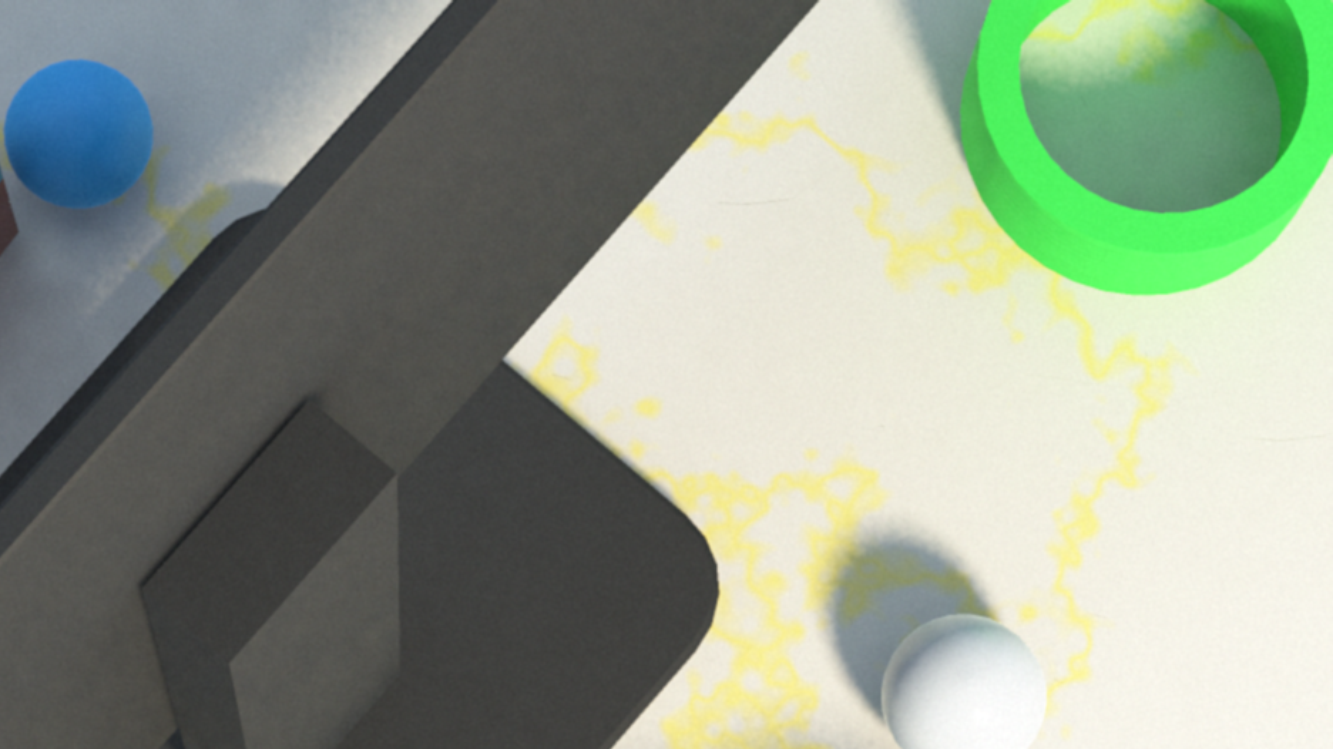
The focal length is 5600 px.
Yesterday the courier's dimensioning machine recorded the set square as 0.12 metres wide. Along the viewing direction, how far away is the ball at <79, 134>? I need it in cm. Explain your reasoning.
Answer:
True size ≈ 3.9 cm
Edge pixels: (4, 134), (153, 134)
Apparent size = 153 − 4 = 149 px
Depth = focal length × true size ÷ apparent size = 5600 × 3.9 ÷ 149 = 146.6 cm
